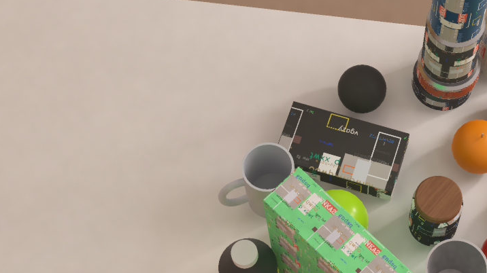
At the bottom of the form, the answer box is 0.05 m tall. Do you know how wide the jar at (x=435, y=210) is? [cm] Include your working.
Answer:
Depth ≈ 134.8 cm
Opposite edges: (411, 205), (460, 217)
Apparent size = √((460 - 411)² + (217 - 205)²) = 50 px
Focal length ≈ 1100 px
Real size = depth · apparent size / focal length = 134.8 · 50 / 1100 = 6.1 cm
